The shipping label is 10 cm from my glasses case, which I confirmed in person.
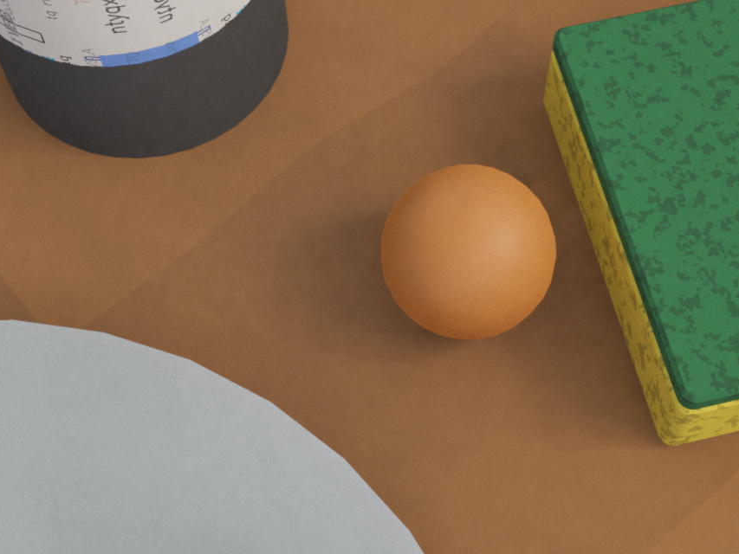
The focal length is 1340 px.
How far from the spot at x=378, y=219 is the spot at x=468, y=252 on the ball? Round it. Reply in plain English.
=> My estimate is 5 cm.
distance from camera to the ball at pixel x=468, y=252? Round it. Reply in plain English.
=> I'd estimate 28 cm.
